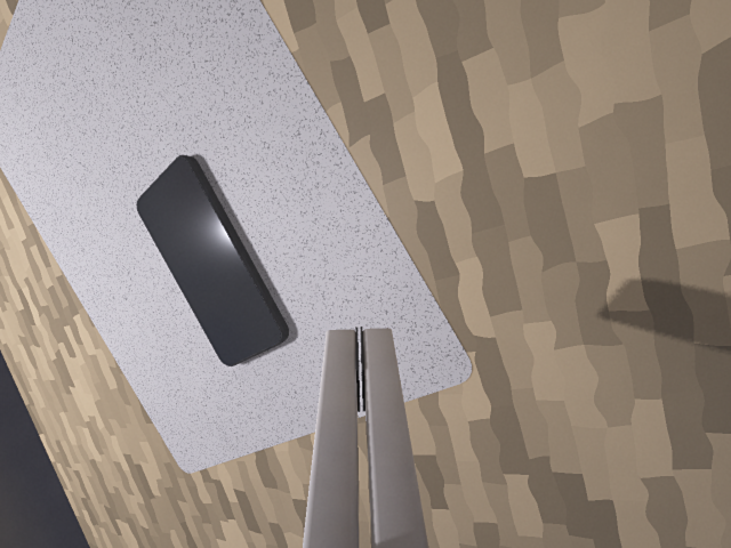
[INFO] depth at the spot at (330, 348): 8.3 centimetres
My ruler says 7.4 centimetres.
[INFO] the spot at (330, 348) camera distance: 7.4 centimetres
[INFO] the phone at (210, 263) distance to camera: 18.4 centimetres
